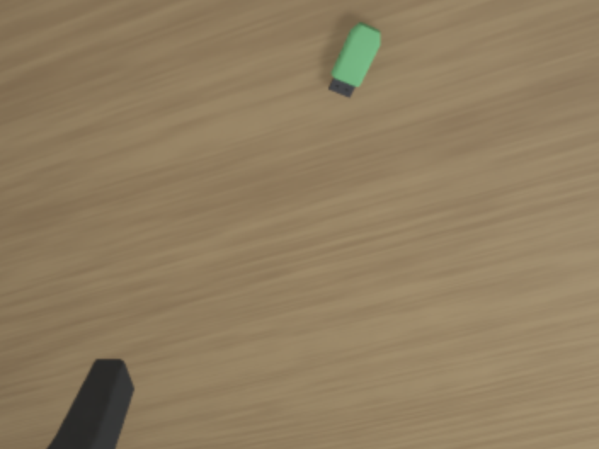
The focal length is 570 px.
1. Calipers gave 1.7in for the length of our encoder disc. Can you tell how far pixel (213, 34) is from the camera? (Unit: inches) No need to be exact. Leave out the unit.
13
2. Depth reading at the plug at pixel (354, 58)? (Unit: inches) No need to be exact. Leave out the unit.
13
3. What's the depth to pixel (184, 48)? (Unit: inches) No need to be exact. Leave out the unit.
13
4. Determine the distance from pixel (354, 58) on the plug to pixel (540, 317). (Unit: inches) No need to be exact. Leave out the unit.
11
